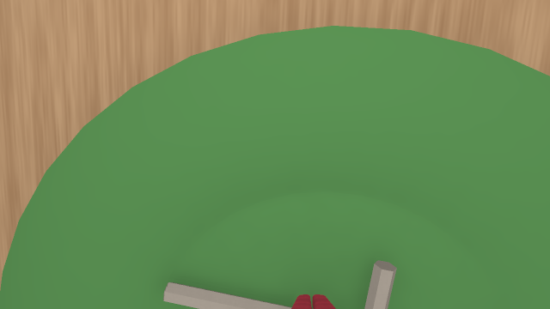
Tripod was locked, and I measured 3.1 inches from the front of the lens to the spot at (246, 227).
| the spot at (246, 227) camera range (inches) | 3.1 |
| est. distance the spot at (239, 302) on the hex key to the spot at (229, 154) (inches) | 1.4 |
